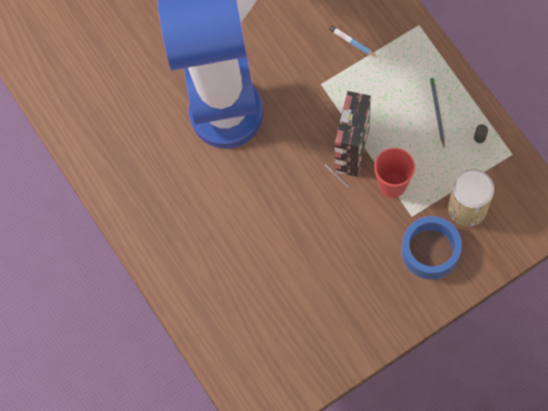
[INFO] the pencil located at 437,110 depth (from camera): 2.4 metres
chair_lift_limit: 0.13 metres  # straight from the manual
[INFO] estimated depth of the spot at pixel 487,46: 3.1 metres
